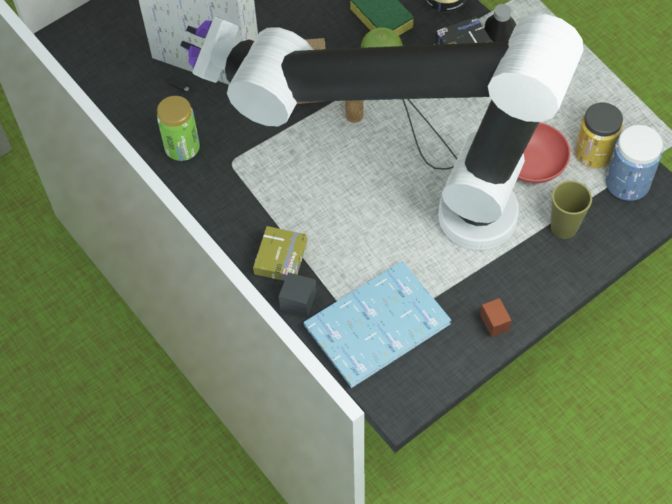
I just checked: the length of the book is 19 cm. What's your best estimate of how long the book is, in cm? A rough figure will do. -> 19
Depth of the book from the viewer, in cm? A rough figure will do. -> 196
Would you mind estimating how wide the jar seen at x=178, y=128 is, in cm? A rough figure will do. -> 6
